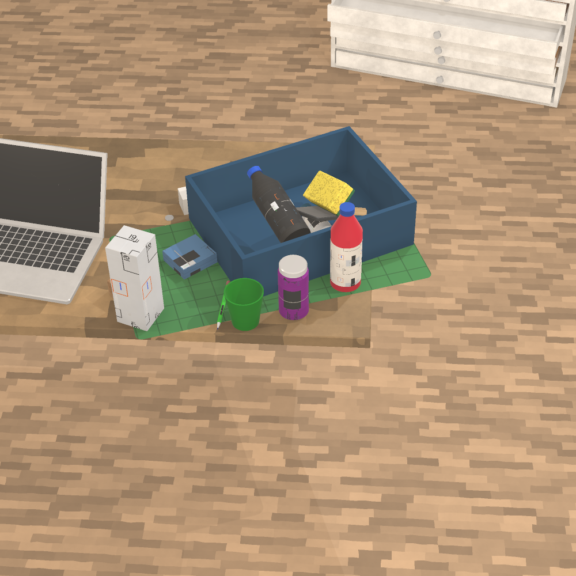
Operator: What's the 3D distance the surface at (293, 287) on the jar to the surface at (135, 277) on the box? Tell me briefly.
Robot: Looks like 0.31m.
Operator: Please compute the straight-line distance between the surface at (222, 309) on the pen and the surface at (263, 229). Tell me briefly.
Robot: Roughly 0.27m in a straight line.
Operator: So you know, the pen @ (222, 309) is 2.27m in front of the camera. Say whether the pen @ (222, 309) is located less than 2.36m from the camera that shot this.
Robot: yes
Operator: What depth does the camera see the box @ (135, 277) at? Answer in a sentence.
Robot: The depth is 2.15m.
